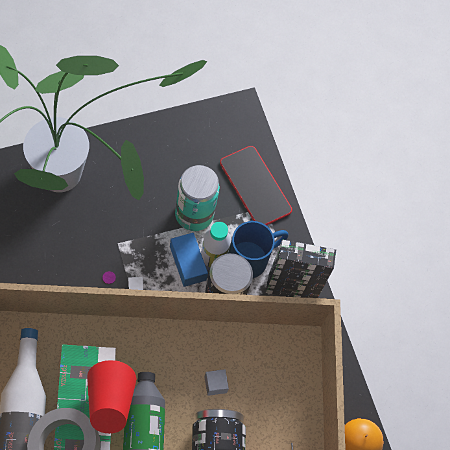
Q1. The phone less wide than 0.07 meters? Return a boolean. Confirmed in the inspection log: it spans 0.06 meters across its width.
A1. true

